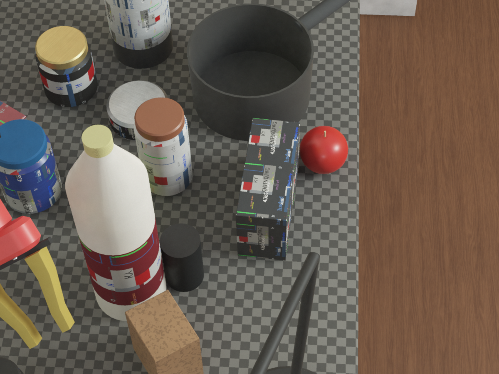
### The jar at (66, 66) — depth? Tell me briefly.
1.395 metres from the camera.

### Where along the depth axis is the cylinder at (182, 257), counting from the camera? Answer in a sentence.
The cylinder at (182, 257) sits about 1.226 metres away.

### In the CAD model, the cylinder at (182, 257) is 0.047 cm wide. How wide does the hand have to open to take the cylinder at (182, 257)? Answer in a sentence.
Roughly 0.047 metres. The 0.047 cm figure must have the wrong number or unit.

